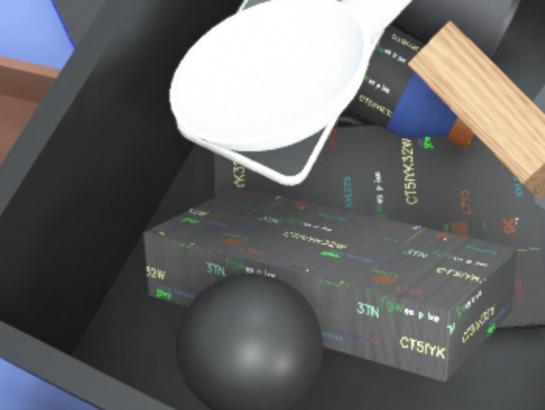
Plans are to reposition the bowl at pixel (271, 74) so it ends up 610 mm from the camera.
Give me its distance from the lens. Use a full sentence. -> The camera sees the bowl at pixel (271, 74) at a depth of 511 mm.
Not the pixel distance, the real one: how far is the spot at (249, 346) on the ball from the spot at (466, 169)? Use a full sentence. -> Taking depth into account, the spot at (249, 346) on the ball and the spot at (466, 169) are 232 mm apart.
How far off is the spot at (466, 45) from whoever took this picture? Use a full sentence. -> The spot at (466, 45) has a depth from the camera of 499 mm.
